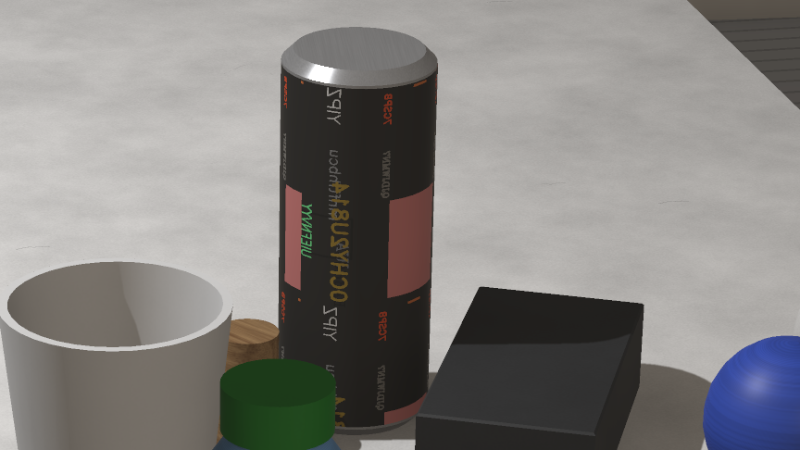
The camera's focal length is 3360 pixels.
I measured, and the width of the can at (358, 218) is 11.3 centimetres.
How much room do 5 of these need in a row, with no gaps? 56.5 centimetres.
